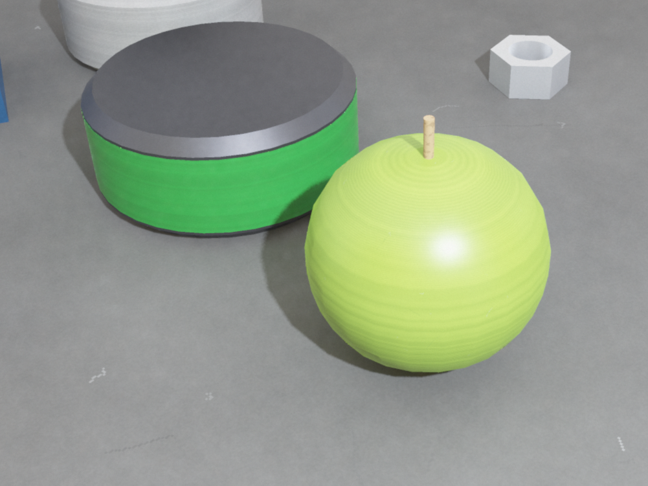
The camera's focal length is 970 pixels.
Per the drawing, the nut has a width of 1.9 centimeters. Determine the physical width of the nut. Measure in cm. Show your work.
Actual size = 1.9 cm, as given
There's nothing to calculate: the width is 1.9 cm.
